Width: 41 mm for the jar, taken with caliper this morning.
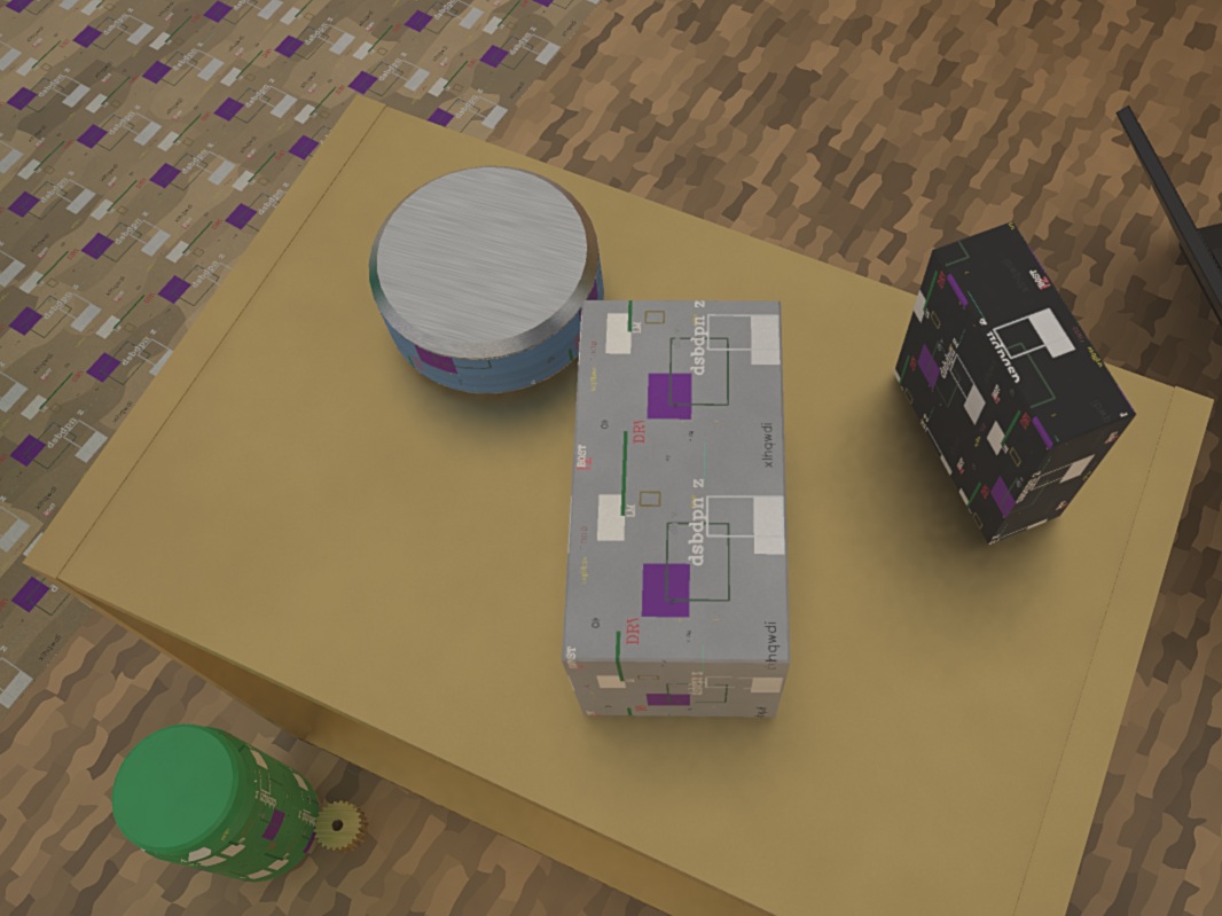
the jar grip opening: 41 mm
